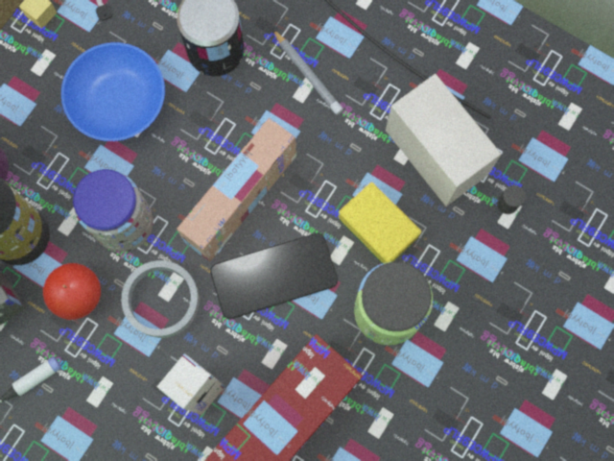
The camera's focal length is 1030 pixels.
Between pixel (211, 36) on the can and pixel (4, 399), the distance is 50 cm.
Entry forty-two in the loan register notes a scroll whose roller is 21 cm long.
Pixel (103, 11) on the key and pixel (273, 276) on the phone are 42 cm apart.
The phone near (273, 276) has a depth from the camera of 126 cm.
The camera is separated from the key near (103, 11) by 134 cm.
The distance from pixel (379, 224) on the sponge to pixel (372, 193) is 4 cm.
